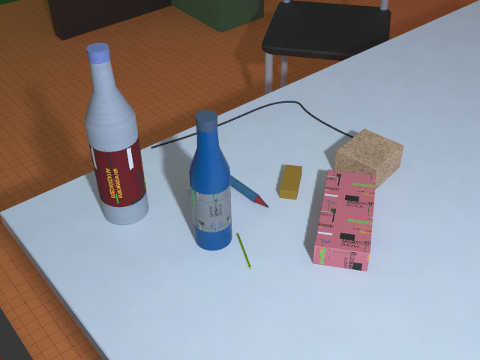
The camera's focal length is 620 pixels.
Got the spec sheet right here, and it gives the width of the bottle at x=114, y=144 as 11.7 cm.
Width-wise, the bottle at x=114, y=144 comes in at 11.7 cm.
